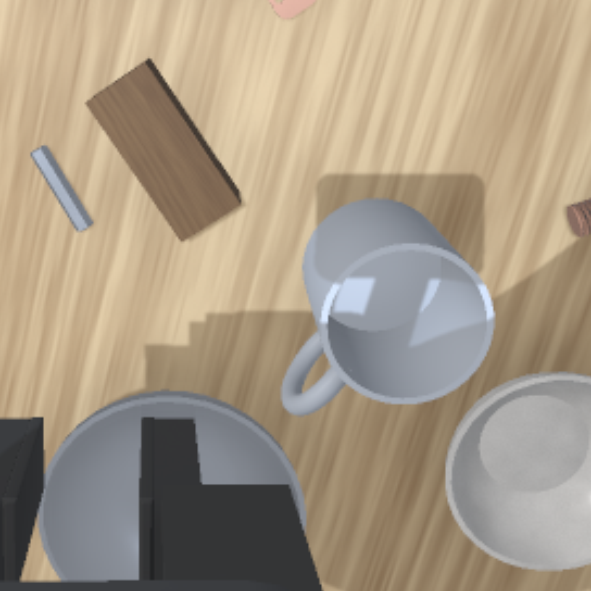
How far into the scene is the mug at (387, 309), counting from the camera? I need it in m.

Close to 0.467 m.

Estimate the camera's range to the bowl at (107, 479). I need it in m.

Looks like 0.487 m.

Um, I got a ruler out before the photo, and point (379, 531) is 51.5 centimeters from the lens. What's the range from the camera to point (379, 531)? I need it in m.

The camera is 0.515 m from point (379, 531).

